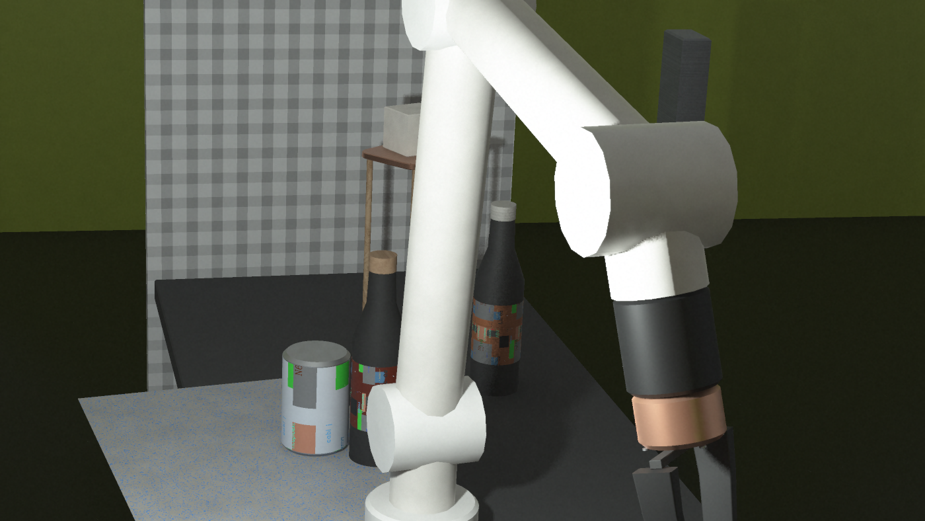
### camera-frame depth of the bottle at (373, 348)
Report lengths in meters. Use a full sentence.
The distance from the camera to the bottle at (373, 348) is 1.84m.

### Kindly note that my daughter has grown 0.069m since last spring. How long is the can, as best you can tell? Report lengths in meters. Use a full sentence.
Along its longest axis, the can measures 0.13m.

